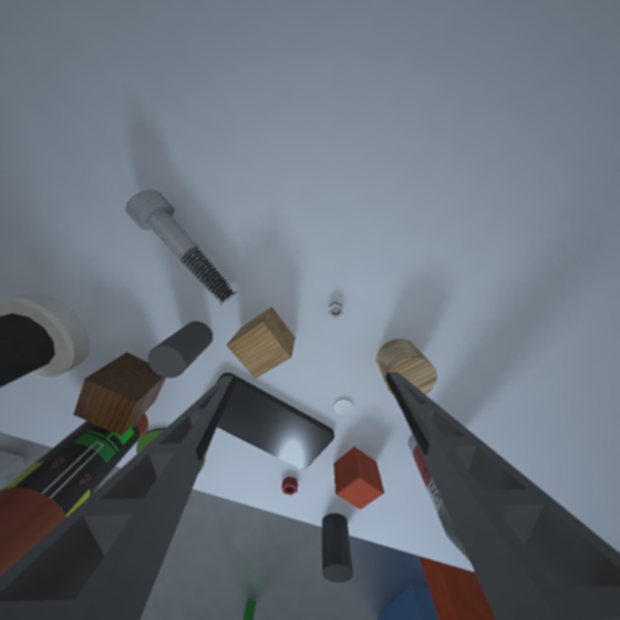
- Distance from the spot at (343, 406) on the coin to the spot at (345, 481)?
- 8.1 centimetres
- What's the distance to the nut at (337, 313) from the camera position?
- The nut at (337, 313) sits about 22.2 centimetres away.
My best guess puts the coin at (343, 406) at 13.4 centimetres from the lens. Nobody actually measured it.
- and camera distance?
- I'd say 26 centimetres.
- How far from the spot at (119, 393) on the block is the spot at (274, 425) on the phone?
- Roughly 15.5 centimetres in a straight line.
